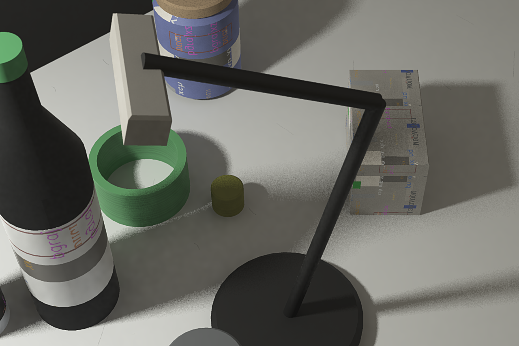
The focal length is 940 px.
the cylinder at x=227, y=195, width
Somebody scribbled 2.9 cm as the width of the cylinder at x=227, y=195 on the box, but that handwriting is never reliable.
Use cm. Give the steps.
Depth ≈ 87.7 cm
Endpoints: (211, 196), (243, 195)
Span in pixels = √((243 - 211)² + (196 - 195)²) = 32 px
True span = depth · span in pixels / focal length = 87.7 · 32 / 940 = 3.0 cm
